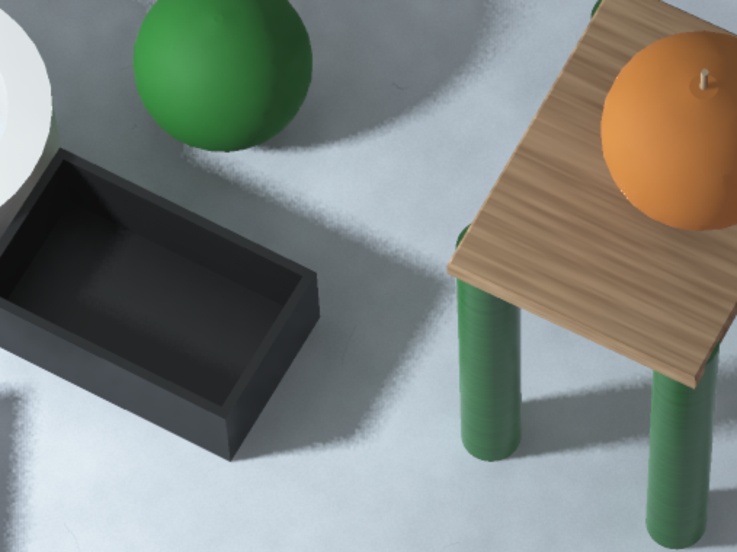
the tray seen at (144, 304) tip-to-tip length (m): 0.11
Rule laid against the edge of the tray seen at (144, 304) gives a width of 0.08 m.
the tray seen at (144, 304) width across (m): 0.08
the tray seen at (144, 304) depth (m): 2.14
